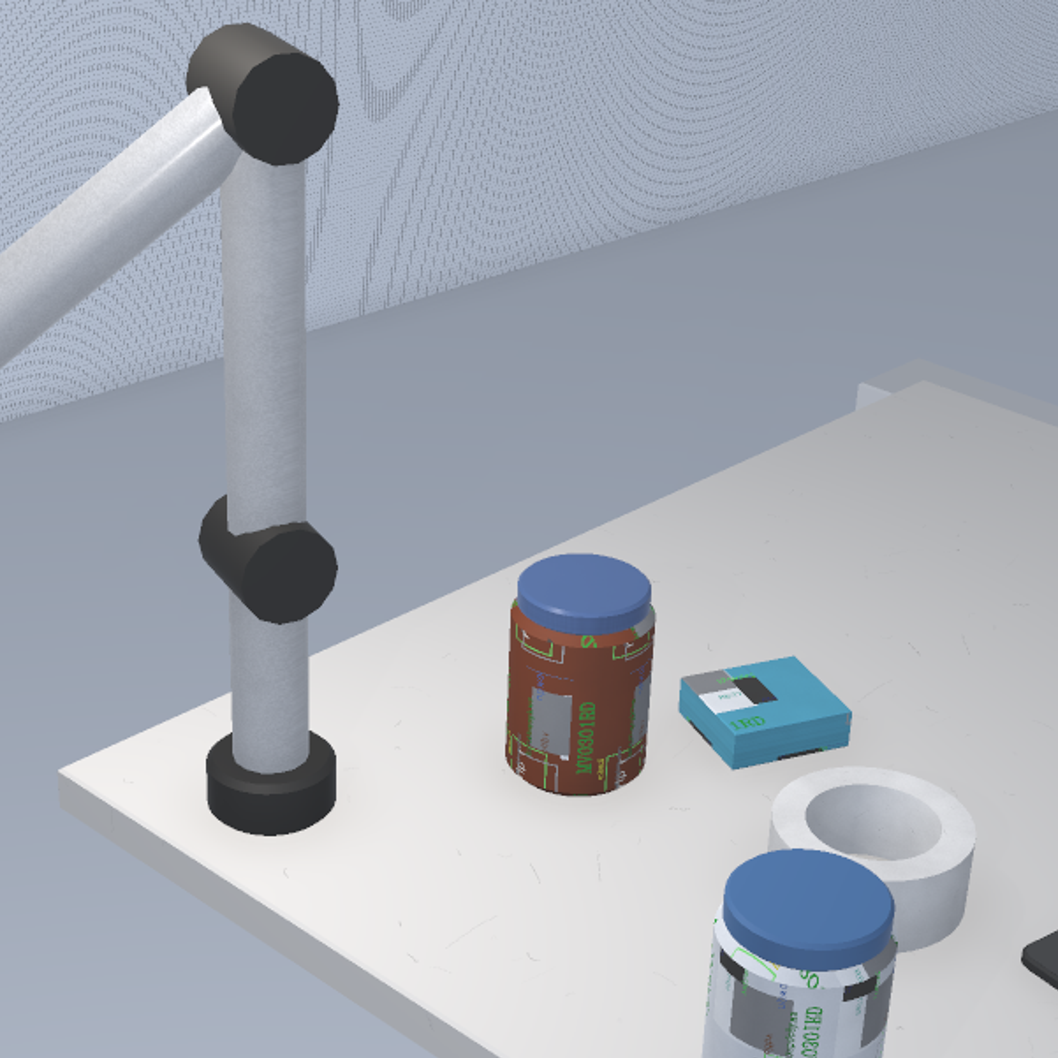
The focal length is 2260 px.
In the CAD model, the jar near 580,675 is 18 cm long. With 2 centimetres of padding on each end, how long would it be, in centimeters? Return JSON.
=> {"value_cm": 22}
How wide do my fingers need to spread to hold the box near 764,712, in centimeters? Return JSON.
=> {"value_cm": 12}
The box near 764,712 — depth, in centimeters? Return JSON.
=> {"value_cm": 176}
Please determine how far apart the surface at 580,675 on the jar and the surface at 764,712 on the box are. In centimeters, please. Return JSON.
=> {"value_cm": 19}
